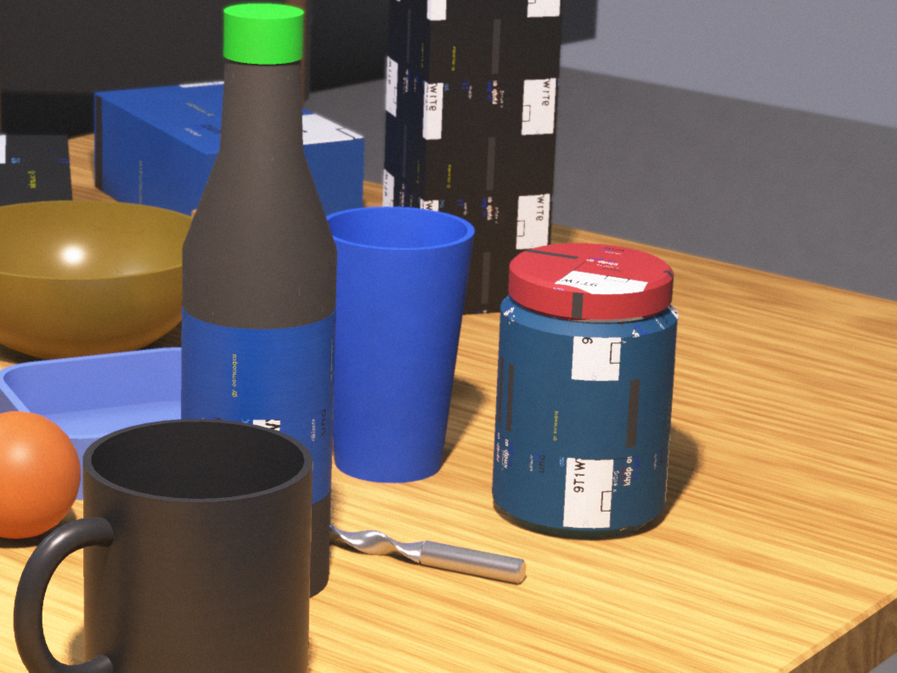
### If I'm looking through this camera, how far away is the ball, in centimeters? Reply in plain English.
It's about 101.8 cm away.

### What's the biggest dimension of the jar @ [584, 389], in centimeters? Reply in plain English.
I'd say 12.6 cm.

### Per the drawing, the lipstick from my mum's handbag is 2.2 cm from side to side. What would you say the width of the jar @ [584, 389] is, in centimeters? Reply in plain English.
7.4 cm wide.

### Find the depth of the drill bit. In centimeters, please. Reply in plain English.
About 102.7 cm from the camera.

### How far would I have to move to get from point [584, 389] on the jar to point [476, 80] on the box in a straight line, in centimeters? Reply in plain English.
About 31.7 cm.

